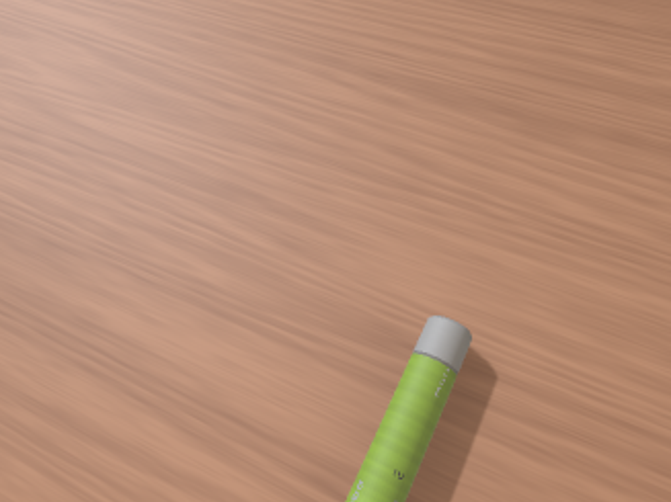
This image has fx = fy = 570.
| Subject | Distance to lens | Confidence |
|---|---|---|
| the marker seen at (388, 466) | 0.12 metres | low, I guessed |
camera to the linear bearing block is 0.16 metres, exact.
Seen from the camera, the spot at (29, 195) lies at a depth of 0.23 metres.
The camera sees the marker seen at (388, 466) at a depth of 0.16 metres.
